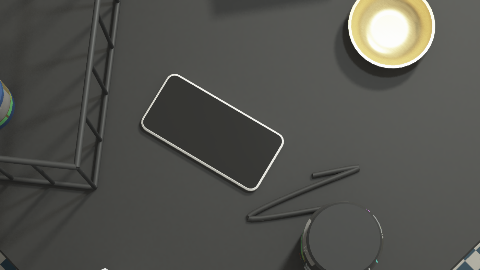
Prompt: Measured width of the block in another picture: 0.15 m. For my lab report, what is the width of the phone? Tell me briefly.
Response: Maybe 0.07 m.

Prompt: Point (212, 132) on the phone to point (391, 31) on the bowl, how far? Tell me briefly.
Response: Just about 0.23 m.

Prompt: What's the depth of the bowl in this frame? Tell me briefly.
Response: It's roughly 1.58 m from the lens.

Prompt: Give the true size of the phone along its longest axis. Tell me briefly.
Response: Around 0.15 m, longest side.

